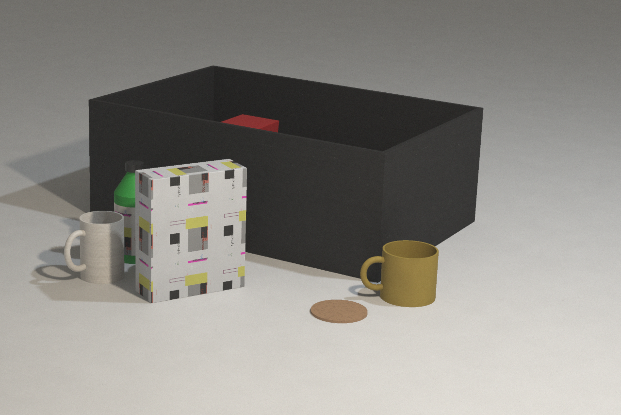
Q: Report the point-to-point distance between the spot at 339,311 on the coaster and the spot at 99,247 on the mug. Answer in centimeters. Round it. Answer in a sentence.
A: Going straight from the spot at 339,311 on the coaster to the spot at 99,247 on the mug covers 40 cm.
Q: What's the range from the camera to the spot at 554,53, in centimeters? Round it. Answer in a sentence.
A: The depth at the spot at 554,53 is 418 cm.
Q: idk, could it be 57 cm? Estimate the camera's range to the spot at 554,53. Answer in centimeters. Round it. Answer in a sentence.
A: The camera sees the spot at 554,53 at a depth of 418 cm.
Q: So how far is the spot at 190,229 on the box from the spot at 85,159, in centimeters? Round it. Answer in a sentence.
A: A string stretched from the spot at 190,229 on the box to the spot at 85,159 would measure 83 cm.
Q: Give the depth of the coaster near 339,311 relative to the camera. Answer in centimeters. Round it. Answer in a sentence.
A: Relative to the camera, the coaster near 339,311 sits at a depth of 204 cm.
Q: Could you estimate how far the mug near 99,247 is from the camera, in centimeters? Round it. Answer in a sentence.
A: The z-distance from the camera to the mug near 99,247 is 211 cm.
